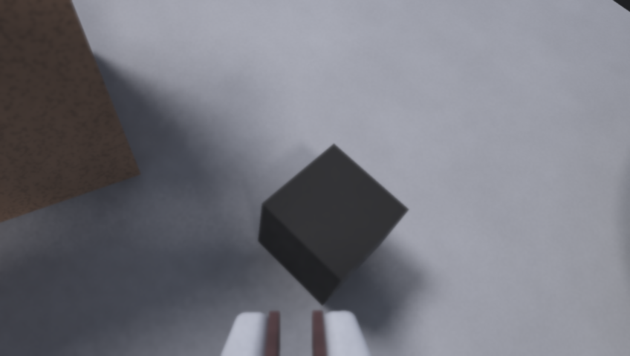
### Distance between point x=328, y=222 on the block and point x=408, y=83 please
about 81 mm

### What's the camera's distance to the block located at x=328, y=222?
about 105 mm

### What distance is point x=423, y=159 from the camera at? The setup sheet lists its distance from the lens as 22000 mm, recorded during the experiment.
Roughly 149 mm. The 22000 mm figure must have the wrong number or unit.

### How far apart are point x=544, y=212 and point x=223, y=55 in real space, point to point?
about 122 mm

